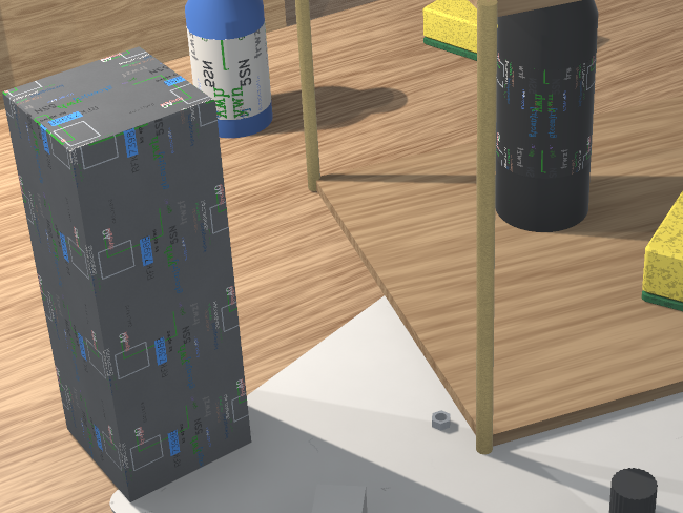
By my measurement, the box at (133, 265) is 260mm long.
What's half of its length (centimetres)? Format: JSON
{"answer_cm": 13}
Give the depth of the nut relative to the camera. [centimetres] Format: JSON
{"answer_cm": 93.9}
